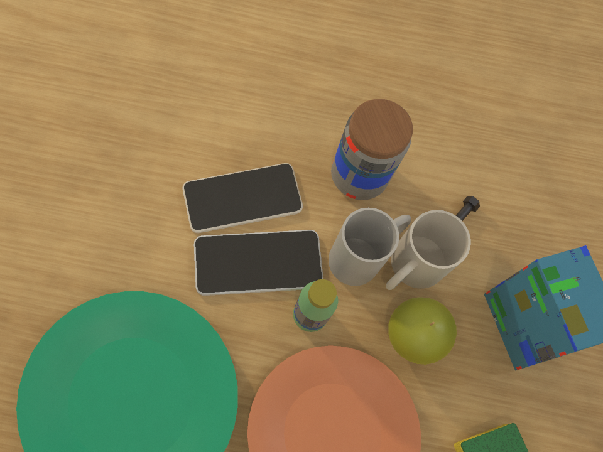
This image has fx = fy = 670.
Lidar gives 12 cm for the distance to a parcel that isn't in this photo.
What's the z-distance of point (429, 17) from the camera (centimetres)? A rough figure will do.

101 cm.

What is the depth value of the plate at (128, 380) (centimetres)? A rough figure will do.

79 cm.

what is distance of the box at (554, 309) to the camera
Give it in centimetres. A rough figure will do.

72 cm.

